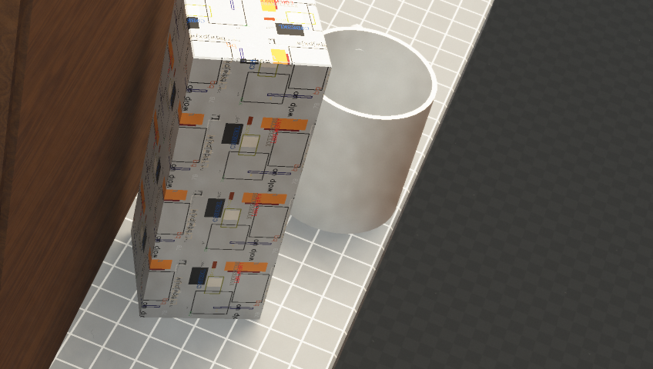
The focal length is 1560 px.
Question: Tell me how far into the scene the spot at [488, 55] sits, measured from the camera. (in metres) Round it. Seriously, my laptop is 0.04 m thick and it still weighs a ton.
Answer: 2.45 m

